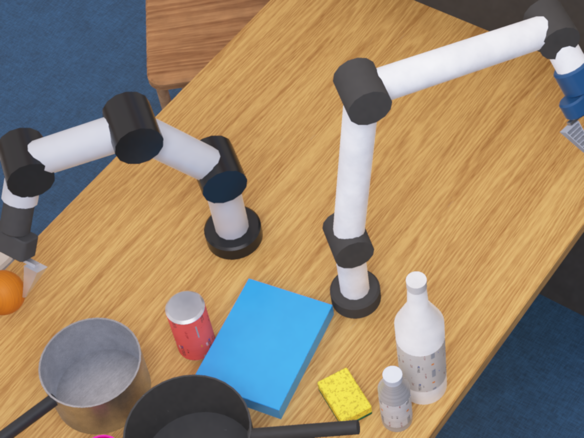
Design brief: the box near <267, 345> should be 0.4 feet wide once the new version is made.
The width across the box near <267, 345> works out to 0.5 feet.
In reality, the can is 0.2 feet wide.
